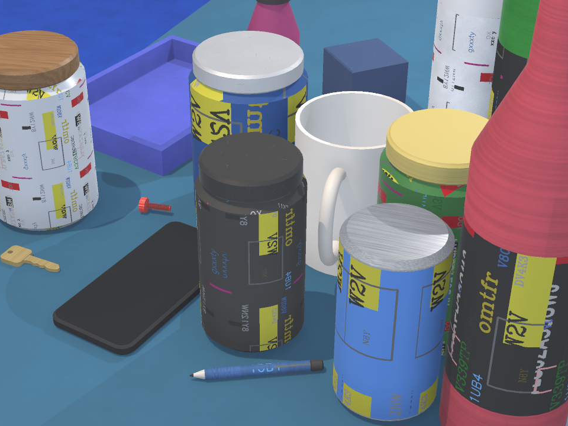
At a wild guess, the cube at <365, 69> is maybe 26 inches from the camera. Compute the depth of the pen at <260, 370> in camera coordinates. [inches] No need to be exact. About 26 inches.
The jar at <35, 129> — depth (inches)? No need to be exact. About 29 inches.
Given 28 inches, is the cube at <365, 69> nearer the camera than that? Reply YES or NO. NO.
